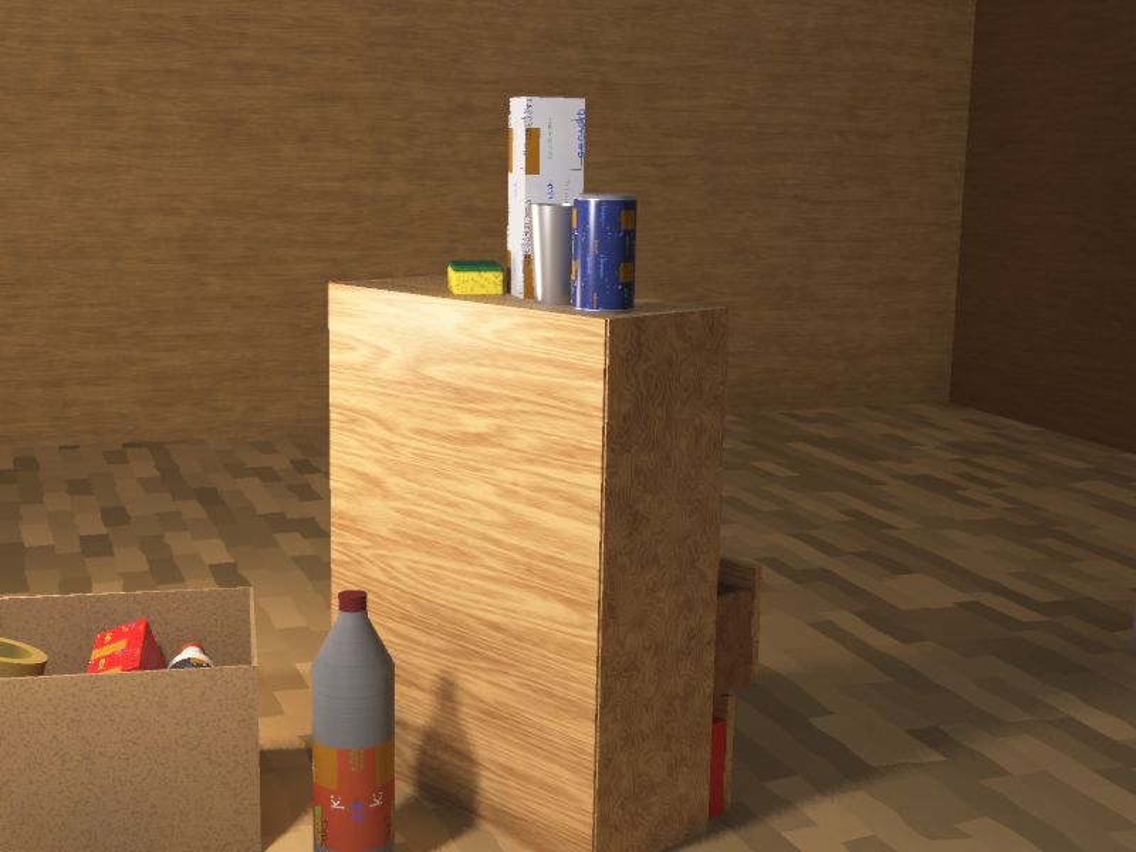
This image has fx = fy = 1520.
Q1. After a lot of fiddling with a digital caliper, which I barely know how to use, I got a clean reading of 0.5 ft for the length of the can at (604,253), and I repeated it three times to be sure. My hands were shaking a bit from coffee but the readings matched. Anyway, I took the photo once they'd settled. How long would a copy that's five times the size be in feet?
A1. 2.5

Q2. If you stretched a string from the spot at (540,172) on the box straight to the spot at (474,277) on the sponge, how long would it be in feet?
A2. 0.6

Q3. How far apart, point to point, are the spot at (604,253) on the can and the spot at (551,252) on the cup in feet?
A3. 0.4

